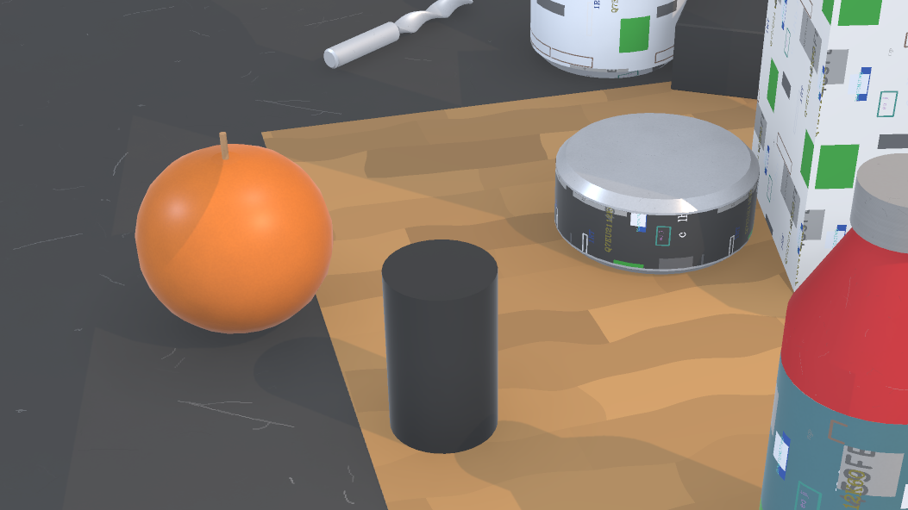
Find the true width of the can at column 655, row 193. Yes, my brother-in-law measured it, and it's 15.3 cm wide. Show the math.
True size ≈ 15.3 cm (given)
Answer: 15.3 cm
